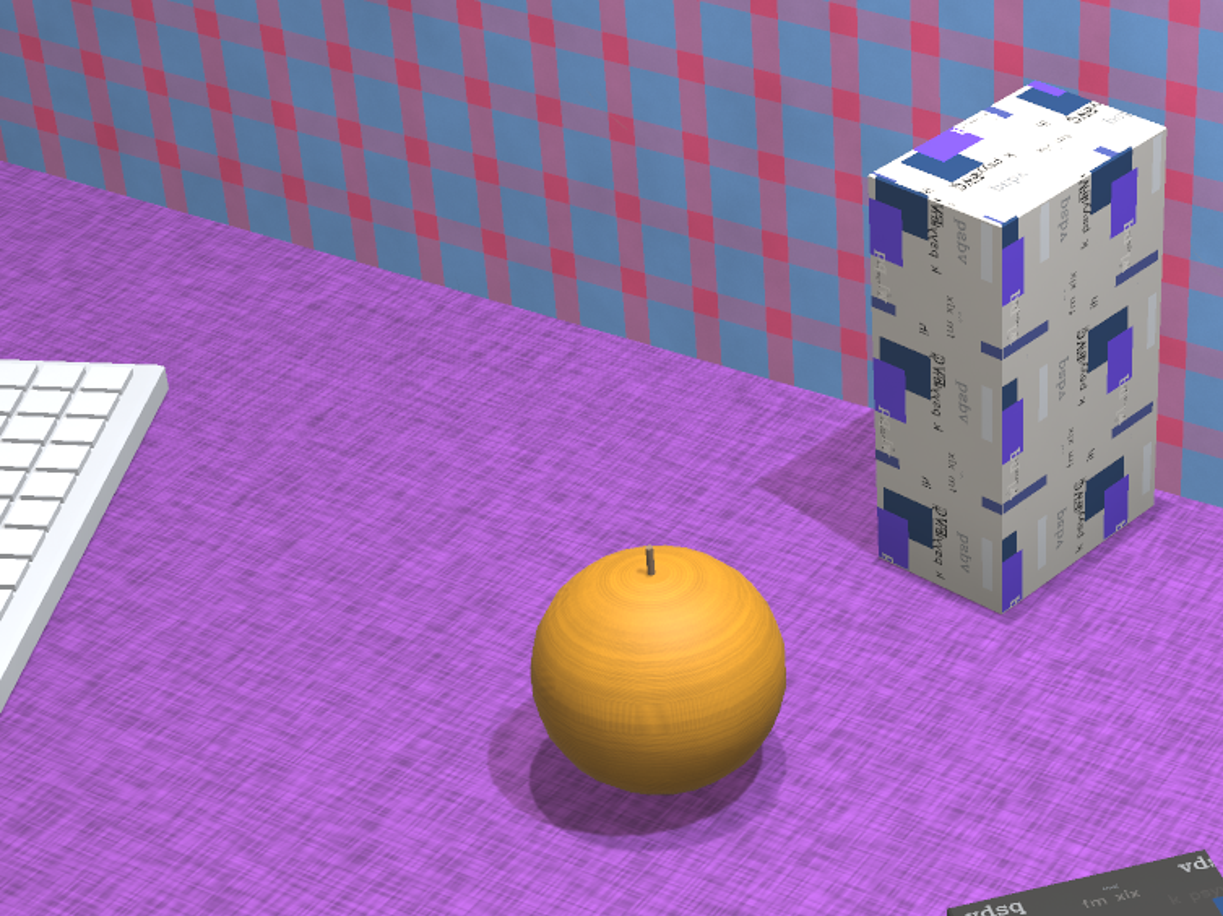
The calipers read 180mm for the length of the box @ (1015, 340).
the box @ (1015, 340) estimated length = 180mm
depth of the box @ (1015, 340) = 1103mm
